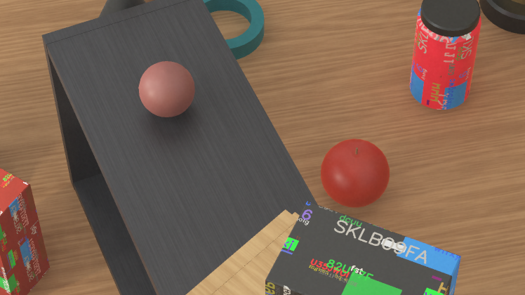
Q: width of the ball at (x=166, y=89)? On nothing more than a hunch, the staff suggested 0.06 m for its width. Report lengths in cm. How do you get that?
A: Distance ~ 137.3 cm
Endpoints: (139, 89), (194, 89)
Size in pixels = 194 - 139 = 55 px
Focal length ~ 1370 px
True size = distance * size in pixels / focal length = 137.3 * 55 / 1370 = 5.5 cm
